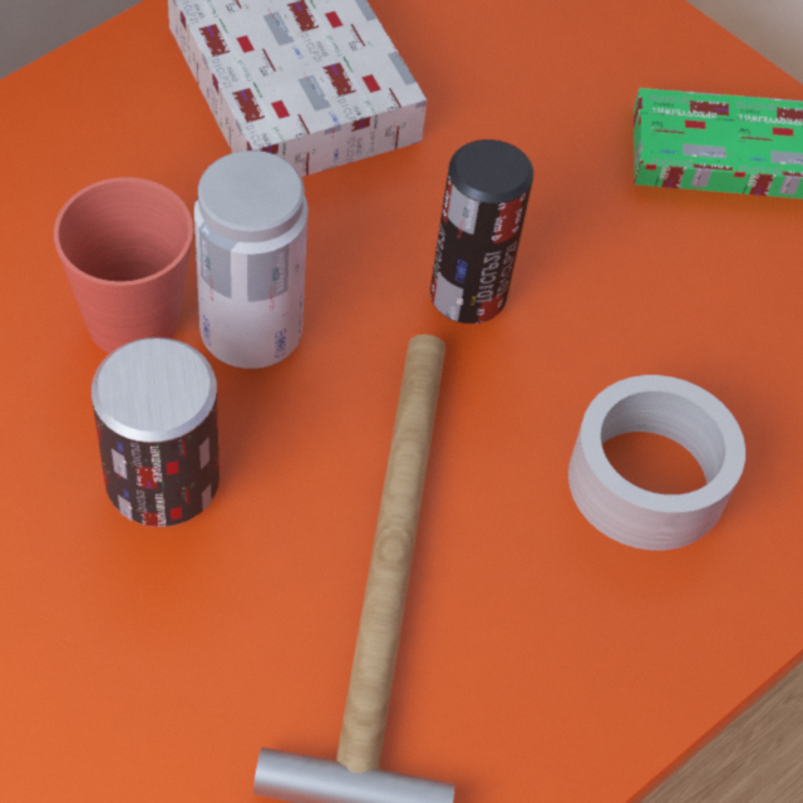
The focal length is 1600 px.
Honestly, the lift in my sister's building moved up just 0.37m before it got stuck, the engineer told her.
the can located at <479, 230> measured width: 0.051m.
